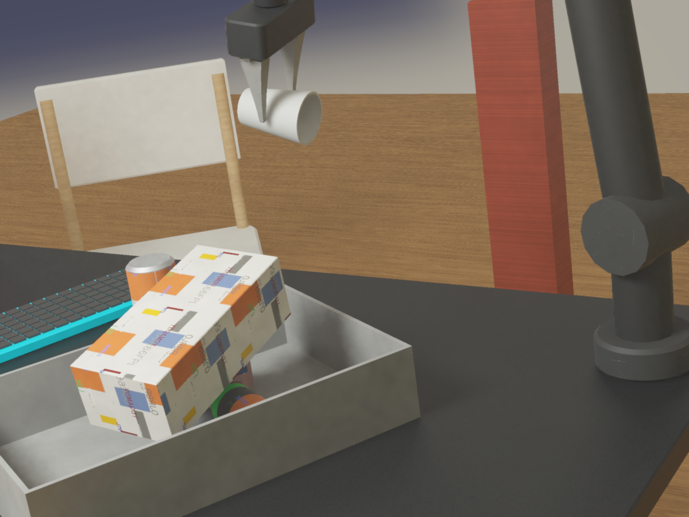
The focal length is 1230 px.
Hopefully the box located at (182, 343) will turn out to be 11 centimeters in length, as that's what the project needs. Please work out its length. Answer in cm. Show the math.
Distance from the camera ≈ 115.0 cm
Endpoints: (99, 426), (277, 257)
Size in the image = √((277 - 99)² + (426 - 257)²) = 245 px
Real size = distance from the camera · size in the image / focal length = 115.0 · 245 / 1230 = 22.9 cm
